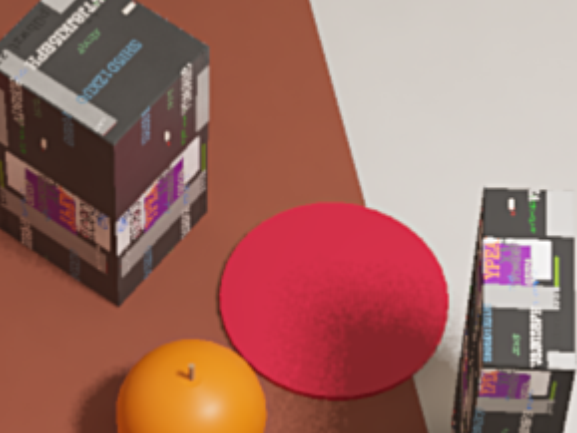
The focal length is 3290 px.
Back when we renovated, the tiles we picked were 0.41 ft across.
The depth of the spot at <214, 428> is 5 ft.
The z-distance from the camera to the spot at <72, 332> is 5 ft.
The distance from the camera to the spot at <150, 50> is 5 ft.
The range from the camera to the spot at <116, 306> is 5 ft.
